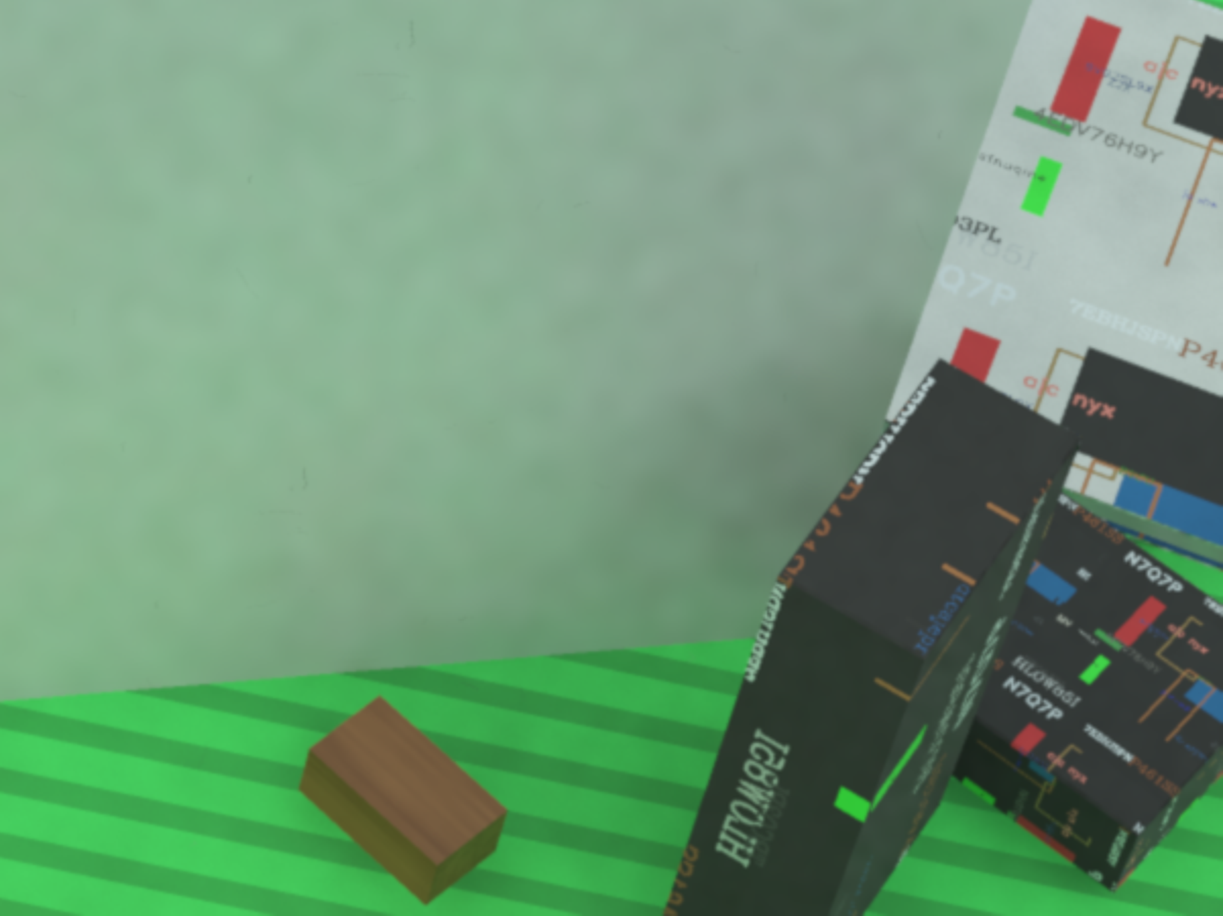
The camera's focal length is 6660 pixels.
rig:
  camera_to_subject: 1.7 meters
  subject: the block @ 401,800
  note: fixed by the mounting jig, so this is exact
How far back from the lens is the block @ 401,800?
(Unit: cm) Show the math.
Distance ≈ 170.0 cm (as stated)
No estimate is needed, so the answer is 170.0 cm.
